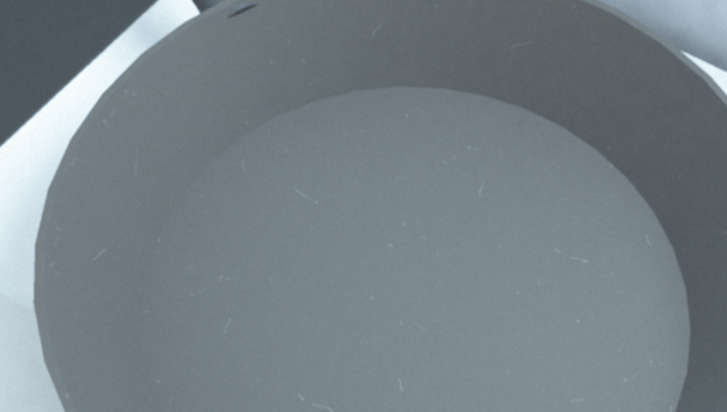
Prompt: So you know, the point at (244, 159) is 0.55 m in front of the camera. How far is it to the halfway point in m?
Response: 0.275 m

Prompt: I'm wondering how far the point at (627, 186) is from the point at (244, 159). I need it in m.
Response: 0.171 m

